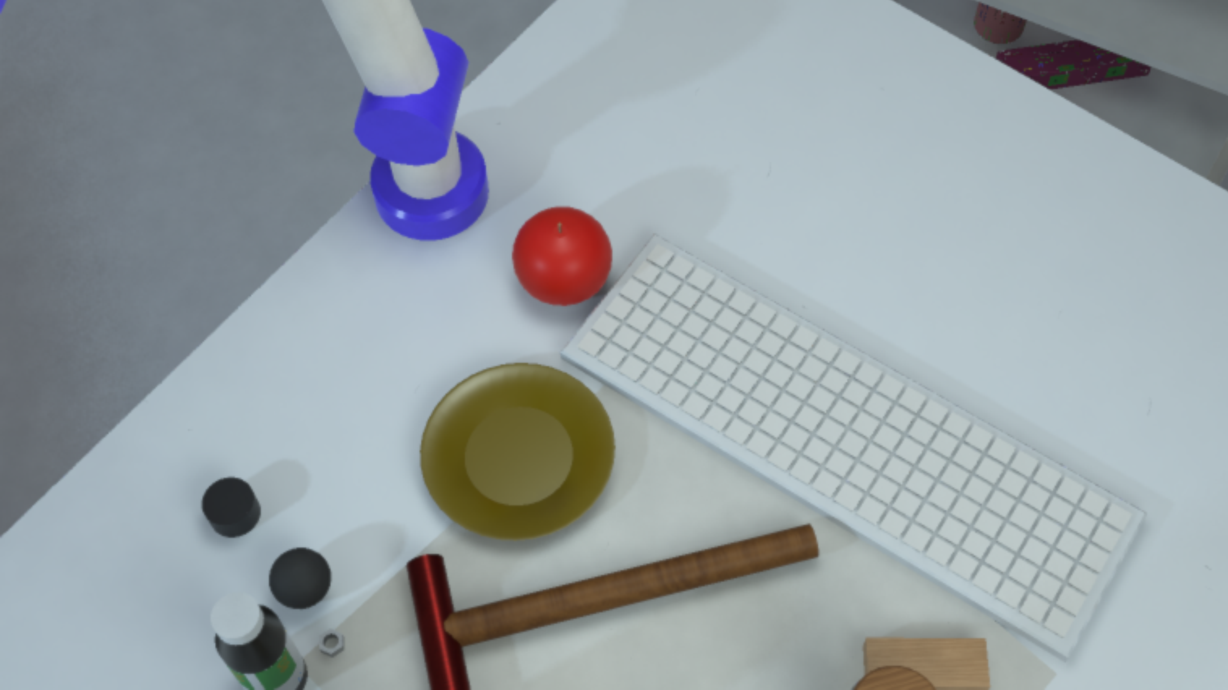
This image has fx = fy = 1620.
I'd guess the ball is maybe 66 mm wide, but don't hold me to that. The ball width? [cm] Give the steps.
Depth ≈ 112.1 cm
Edge pixels: (269, 578), (331, 578)
Apparent size = 331 − 269 = 62 px
Real size = depth × apparent size / focal length = 112.1 × 62 / 1620 = 4.3 cm
